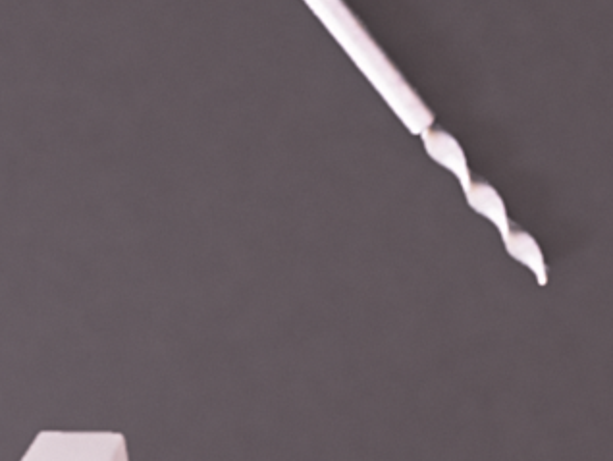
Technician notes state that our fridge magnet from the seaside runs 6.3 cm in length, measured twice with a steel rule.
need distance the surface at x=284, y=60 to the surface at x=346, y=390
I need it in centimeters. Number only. 7.4
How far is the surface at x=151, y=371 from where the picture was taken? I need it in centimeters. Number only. 19.6
